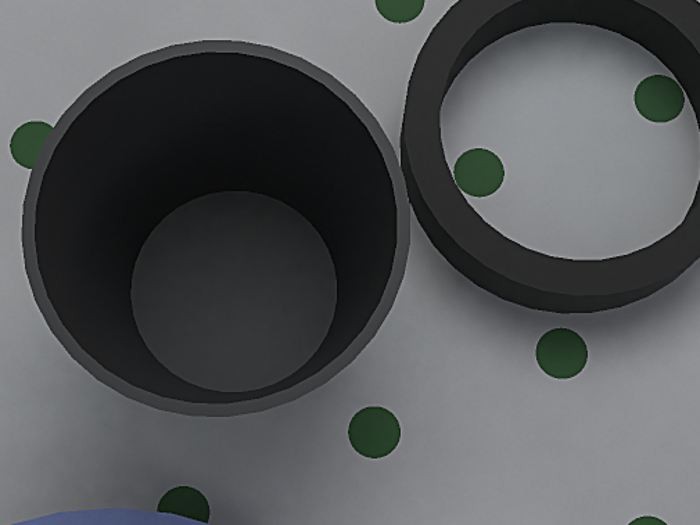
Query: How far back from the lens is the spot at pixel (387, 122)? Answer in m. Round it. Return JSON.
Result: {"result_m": 0.45}
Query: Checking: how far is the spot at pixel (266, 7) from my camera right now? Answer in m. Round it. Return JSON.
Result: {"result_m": 0.46}
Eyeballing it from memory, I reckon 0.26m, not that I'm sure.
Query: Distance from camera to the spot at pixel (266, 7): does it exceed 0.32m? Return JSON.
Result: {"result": true}
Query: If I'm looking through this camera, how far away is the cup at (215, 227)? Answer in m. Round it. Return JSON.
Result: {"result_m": 0.44}
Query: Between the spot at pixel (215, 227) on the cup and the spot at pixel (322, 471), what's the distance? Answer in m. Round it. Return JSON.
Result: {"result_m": 0.07}
